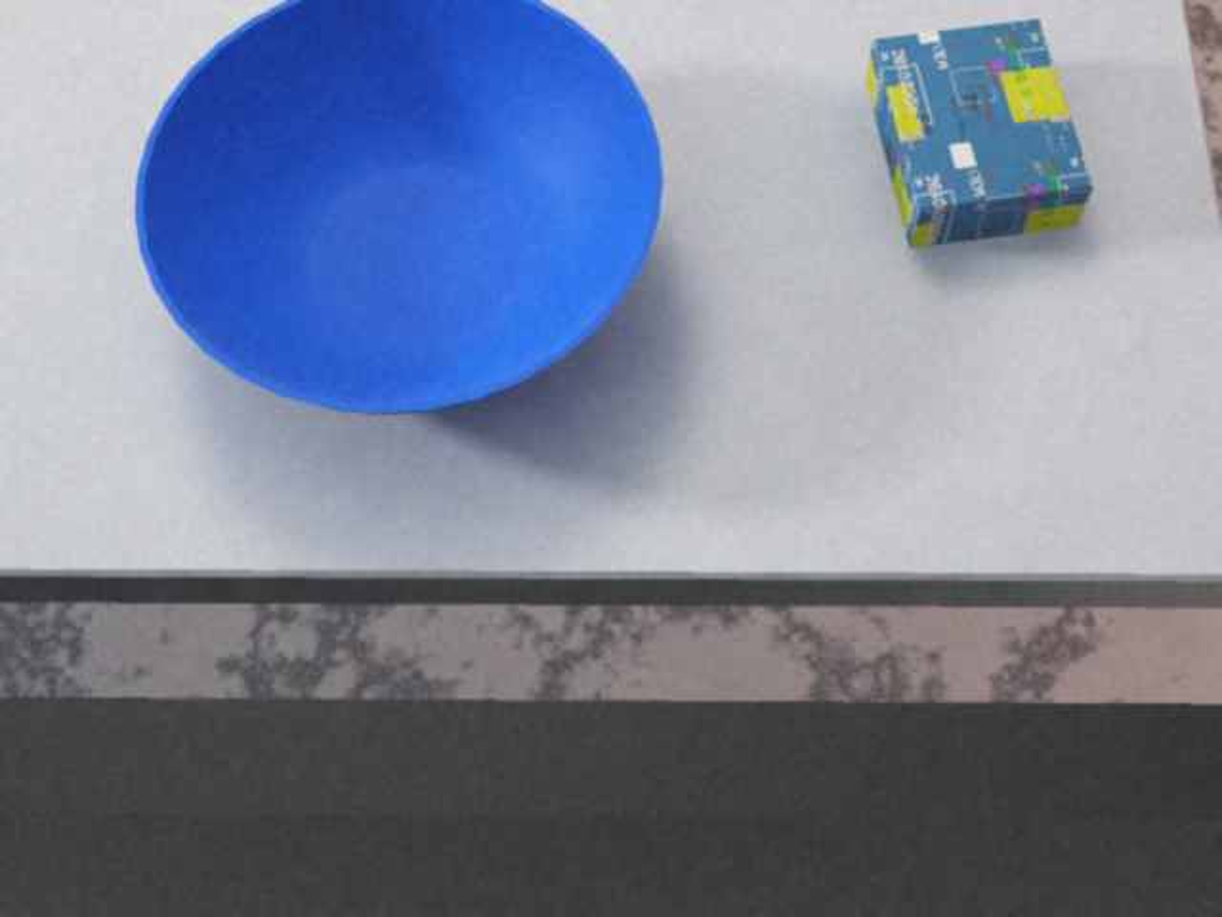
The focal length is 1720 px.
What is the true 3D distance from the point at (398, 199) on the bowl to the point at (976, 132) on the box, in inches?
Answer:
8.7
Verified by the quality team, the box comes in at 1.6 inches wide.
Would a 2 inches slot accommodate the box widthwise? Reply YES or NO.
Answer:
YES
